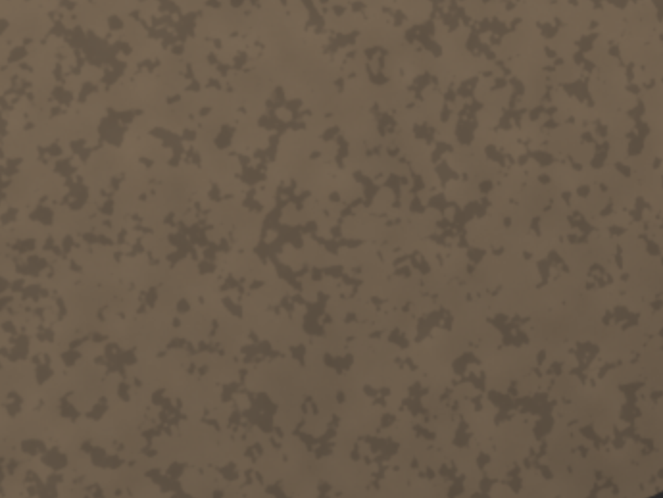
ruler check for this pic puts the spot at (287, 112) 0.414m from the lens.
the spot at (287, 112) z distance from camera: 0.414m.
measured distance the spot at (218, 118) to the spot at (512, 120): 0.058m.
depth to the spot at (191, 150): 0.409m.
